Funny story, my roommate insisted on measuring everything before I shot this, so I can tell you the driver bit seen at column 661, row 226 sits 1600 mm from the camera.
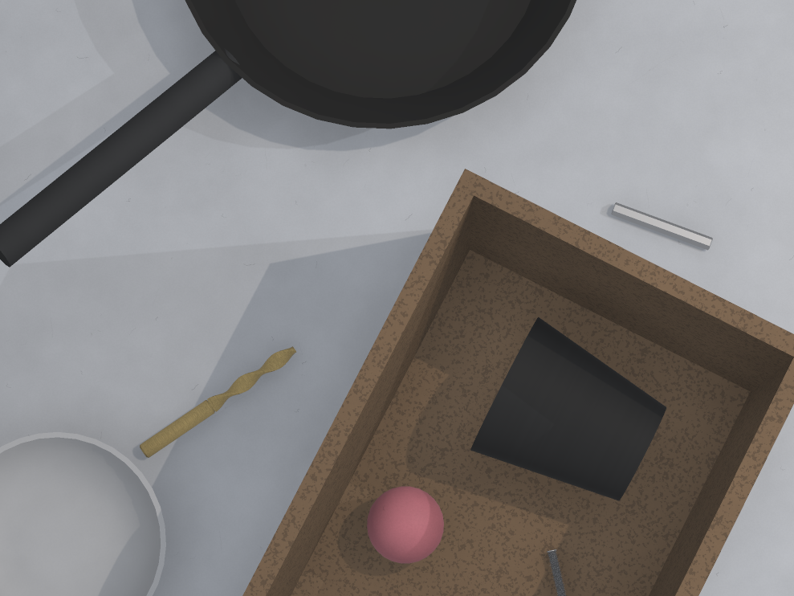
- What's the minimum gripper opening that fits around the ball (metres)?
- 0.05 meters
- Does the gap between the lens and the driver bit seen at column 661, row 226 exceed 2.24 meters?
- No.
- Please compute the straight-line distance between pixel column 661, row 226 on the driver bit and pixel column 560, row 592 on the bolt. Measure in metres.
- It comes to 0.26 meters.
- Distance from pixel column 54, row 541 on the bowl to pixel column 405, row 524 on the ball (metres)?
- It comes to 0.24 meters.
